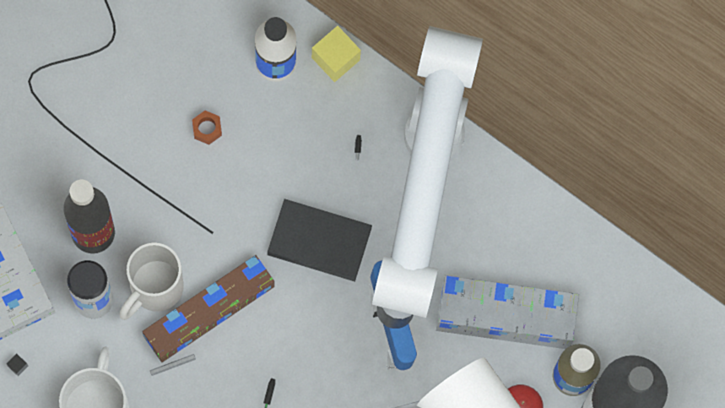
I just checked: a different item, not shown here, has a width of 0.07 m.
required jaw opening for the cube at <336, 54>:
0.05 m
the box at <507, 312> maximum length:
0.18 m
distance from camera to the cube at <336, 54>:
3.8 m
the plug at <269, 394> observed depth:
3.75 m
